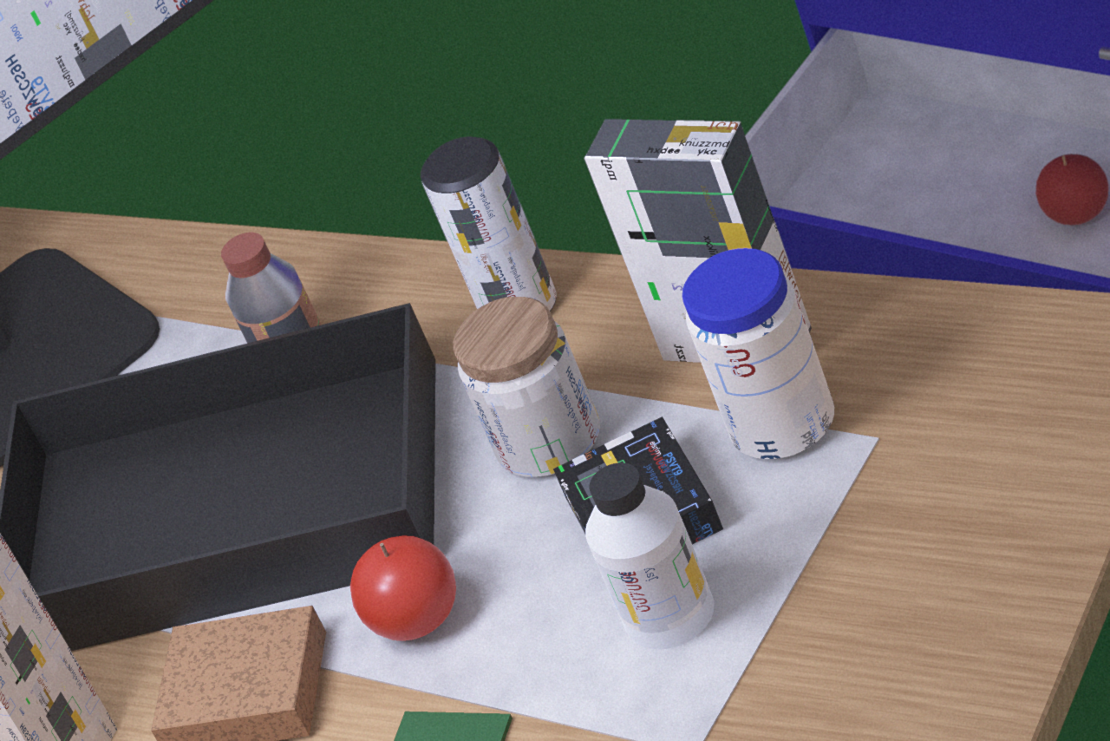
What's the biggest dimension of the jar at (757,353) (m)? Approximately 0.13 m
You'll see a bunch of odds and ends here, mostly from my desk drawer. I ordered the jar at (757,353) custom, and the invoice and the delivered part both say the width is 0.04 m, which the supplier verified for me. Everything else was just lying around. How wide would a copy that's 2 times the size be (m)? 0.08 m
